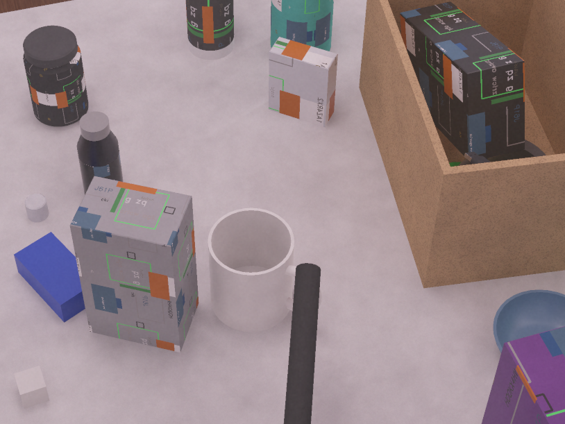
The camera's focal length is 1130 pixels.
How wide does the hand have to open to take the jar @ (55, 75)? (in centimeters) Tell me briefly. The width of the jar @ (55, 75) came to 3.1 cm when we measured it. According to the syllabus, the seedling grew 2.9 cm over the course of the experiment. The jar @ (55, 75) has a width of 3.1 cm.
